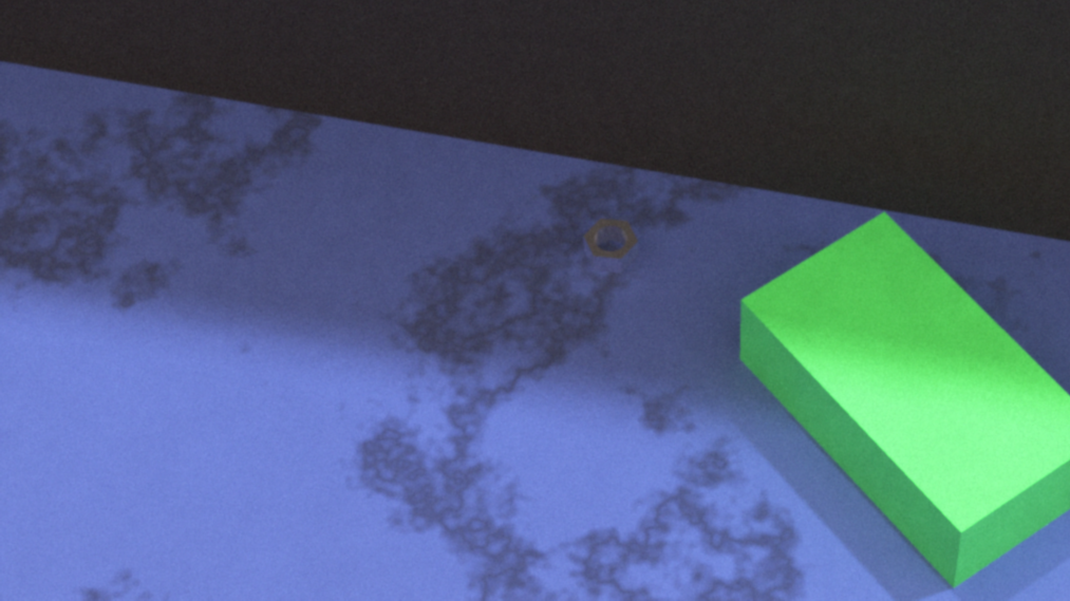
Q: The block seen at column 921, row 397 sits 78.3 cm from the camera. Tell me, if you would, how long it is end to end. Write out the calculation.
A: Depth = 78.3 cm, as given
Edges: (801, 264), (1044, 525)
Size in pixels = sqrt((1044 - 801)**2 + (525 - 264)**2) = 357 px
Focal length ~ 2950 px
Physical size = depth * size in pixels / focal length = 78.3 * 357 / 2950 = 9.5 cm
